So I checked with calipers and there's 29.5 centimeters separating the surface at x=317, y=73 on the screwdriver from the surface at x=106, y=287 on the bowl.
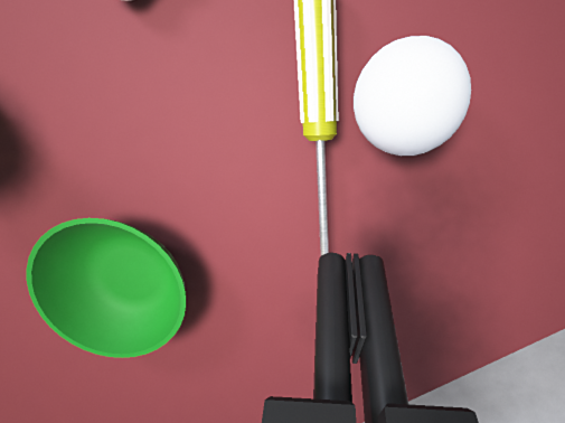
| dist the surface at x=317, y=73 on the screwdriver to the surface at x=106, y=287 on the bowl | 29.5 centimeters |
